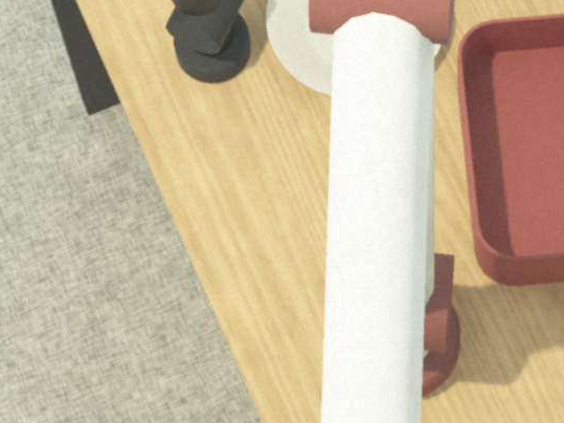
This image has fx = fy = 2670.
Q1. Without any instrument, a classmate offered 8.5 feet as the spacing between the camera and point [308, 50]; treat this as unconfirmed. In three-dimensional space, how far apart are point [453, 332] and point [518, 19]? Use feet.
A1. 1.1

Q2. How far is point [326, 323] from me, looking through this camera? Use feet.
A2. 6.4

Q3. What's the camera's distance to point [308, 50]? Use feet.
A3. 9.2

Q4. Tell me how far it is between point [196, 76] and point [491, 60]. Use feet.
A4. 1

